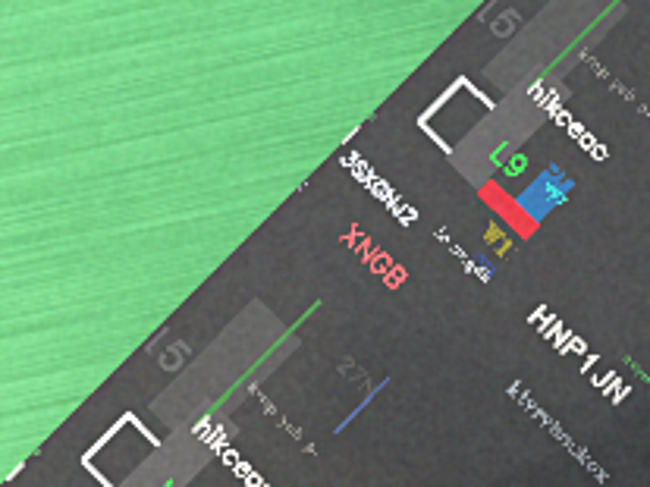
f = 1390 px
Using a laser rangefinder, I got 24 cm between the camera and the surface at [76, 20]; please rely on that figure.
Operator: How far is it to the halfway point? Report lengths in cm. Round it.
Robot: 12 cm
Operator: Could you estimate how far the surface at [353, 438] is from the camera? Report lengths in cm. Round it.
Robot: 23 cm
